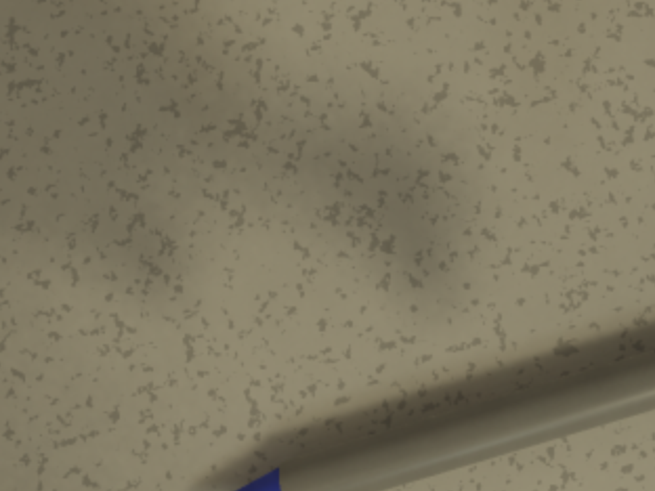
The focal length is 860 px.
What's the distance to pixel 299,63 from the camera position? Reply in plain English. 9.5 in or so.
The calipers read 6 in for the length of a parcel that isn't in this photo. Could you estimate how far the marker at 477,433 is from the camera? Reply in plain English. 9 in, roughly.
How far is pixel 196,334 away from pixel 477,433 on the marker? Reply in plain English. Just about 3.3 in.
